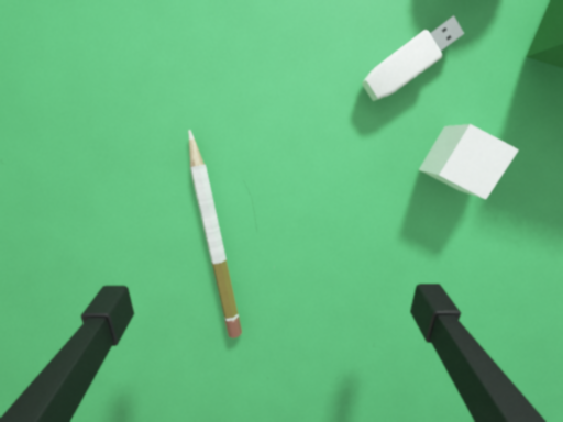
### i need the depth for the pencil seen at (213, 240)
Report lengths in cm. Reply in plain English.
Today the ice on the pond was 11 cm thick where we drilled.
The camera is separated from the pencil seen at (213, 240) by 15.4 cm.

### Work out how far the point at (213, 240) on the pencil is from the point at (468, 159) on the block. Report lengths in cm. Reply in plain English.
The distance from the point at (213, 240) on the pencil to the point at (468, 159) on the block is 11.5 cm.

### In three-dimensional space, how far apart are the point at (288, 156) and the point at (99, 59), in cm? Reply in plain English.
The segment joining the point at (288, 156) and the point at (99, 59) has a length of 9.6 cm.

